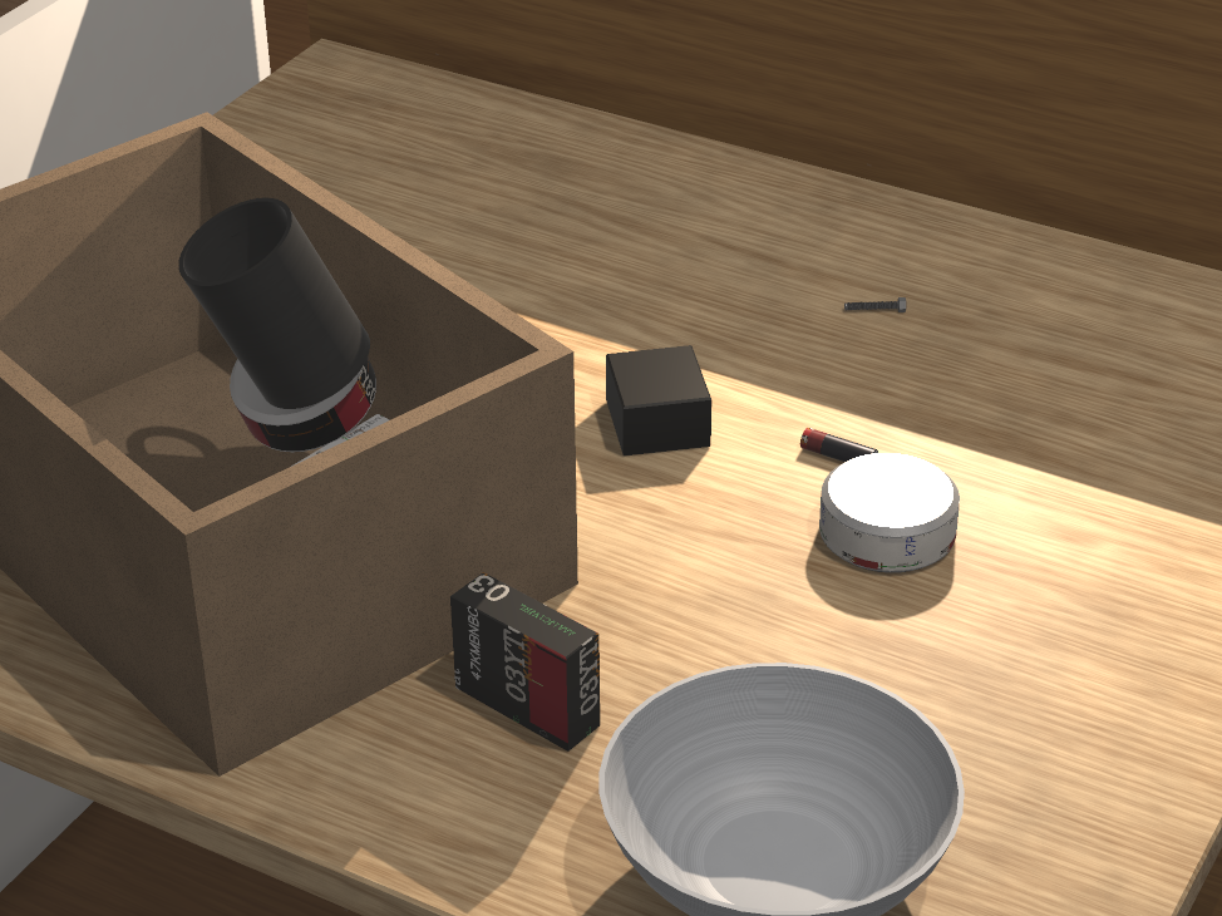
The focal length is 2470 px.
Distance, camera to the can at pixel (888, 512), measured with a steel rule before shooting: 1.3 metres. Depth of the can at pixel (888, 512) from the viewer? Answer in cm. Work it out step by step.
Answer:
Depth = 130.0 cm (given)
So the depth is 130.0 cm.
